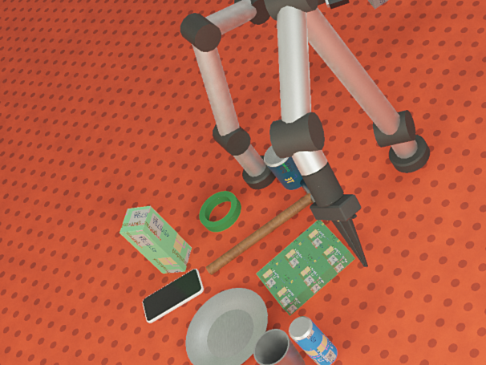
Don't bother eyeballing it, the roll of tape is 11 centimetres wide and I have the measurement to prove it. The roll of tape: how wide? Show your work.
Actual span = 11.0 cm (as stated)
There's nothing to calculate: the width is 11.0 cm.
